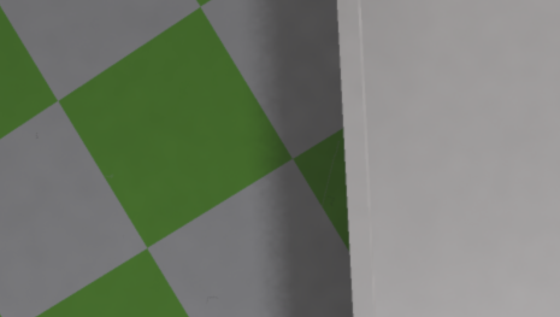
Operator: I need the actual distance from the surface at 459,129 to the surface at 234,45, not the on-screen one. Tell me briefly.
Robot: About 2.9 inches.
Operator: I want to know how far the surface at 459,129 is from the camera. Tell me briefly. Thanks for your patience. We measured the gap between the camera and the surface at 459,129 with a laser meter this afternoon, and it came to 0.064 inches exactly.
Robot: About 8 inches, going by the photo. Is 0.064 inches a typo?
